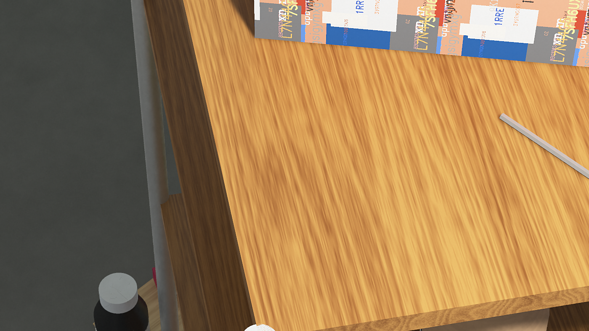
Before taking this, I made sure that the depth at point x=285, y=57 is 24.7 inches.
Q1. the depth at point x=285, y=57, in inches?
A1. The depth of point x=285, y=57 is 24.7 inches.

